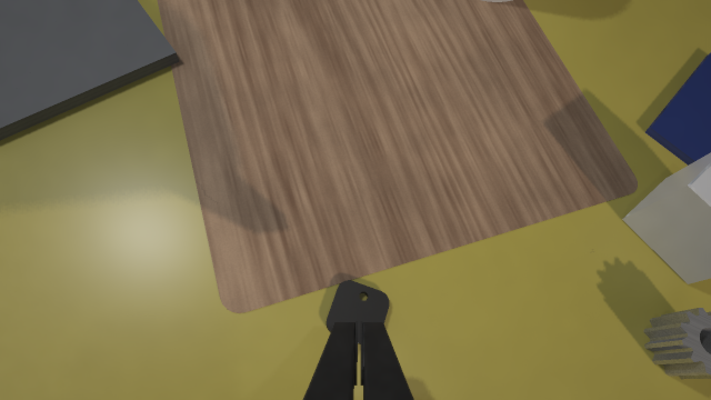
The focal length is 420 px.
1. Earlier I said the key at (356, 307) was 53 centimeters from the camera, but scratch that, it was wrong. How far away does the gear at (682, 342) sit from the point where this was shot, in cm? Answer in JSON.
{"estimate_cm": 17.4}
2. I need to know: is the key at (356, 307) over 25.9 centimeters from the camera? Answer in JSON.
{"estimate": false}
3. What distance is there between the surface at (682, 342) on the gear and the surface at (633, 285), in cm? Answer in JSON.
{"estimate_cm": 3.6}
